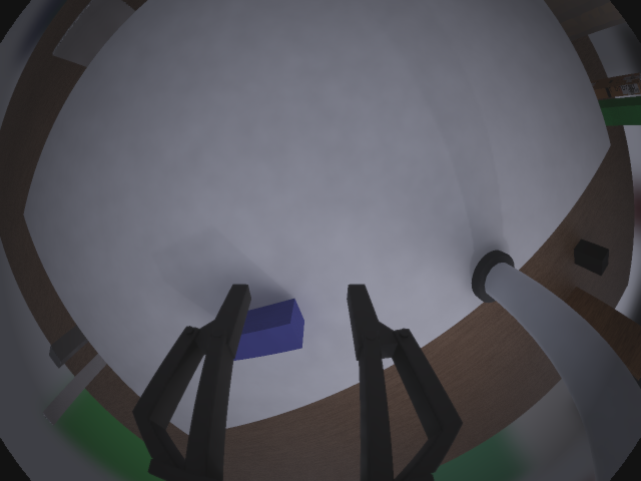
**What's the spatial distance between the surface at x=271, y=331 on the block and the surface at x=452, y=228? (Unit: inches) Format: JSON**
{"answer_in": 11.2}

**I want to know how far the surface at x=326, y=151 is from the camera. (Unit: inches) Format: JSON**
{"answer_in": 10.9}

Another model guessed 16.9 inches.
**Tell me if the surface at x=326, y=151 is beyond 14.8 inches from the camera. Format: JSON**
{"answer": false}

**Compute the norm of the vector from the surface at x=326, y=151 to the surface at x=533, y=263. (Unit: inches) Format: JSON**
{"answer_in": 78.4}

